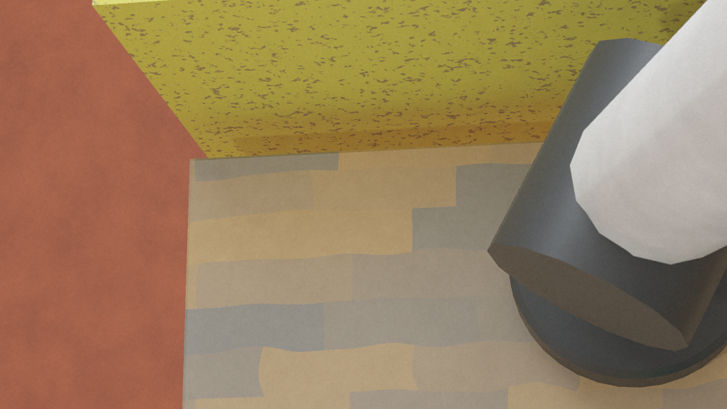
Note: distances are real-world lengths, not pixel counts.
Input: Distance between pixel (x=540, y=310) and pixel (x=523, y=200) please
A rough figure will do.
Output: 0.15 meters.
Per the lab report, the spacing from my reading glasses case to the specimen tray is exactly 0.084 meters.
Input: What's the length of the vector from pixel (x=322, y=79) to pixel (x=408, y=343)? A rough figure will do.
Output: 0.17 meters.
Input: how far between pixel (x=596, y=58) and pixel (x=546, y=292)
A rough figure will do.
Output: 0.12 meters.
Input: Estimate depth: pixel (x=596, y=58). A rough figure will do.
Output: 0.75 meters.
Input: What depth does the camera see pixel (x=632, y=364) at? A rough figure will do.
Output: 0.85 meters.
